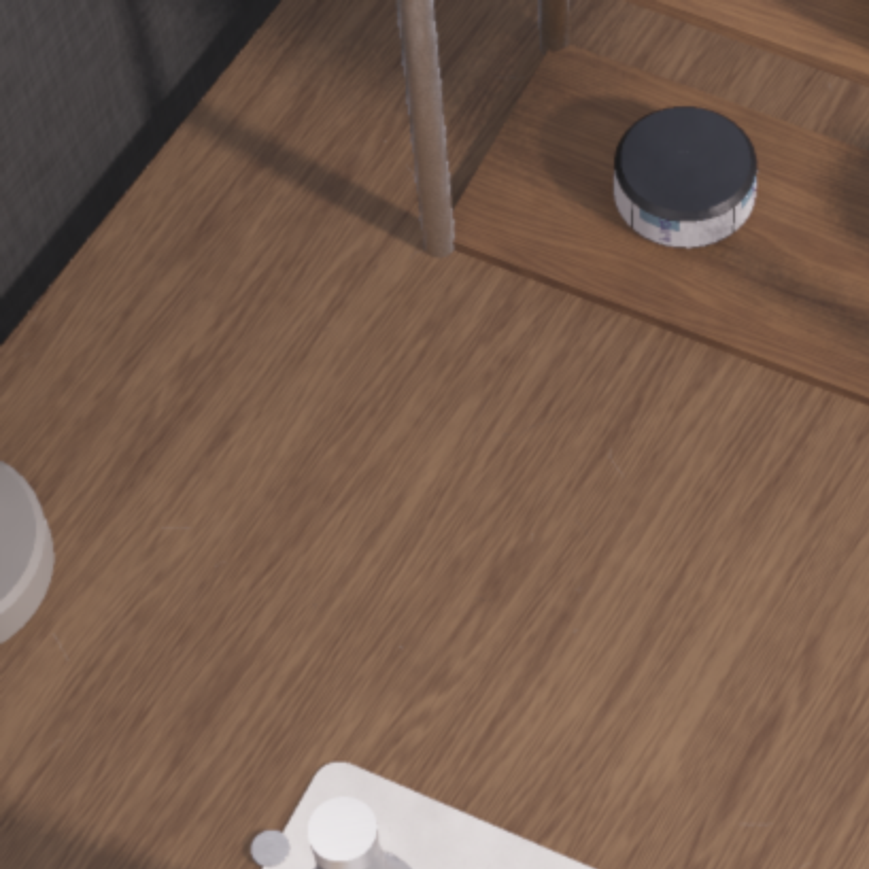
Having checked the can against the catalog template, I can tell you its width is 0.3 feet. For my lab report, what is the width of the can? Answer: 0.3 feet.
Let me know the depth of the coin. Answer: ~5.1 feet.
